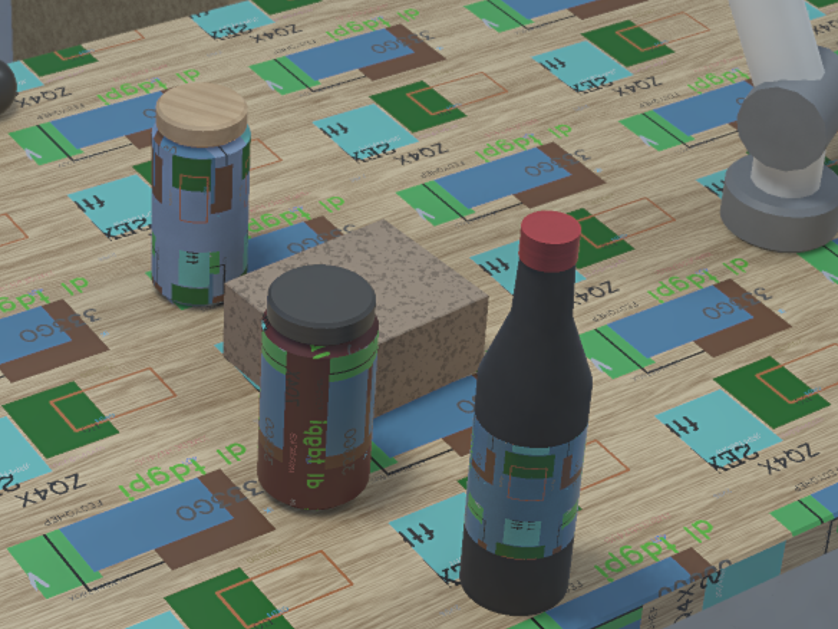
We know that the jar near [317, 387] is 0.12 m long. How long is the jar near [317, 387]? 0.12 m
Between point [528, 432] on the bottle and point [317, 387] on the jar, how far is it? 0.12 m
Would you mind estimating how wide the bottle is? 0.05 m
